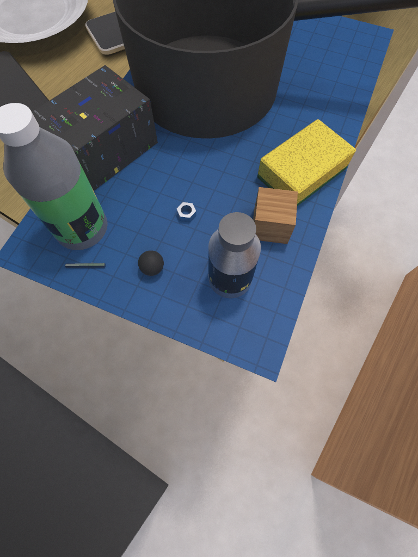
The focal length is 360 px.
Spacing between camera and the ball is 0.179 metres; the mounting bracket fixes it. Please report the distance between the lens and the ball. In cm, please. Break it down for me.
Distance = 17.9 cm, as given
No estimate is needed, so the answer is 17.9 cm.
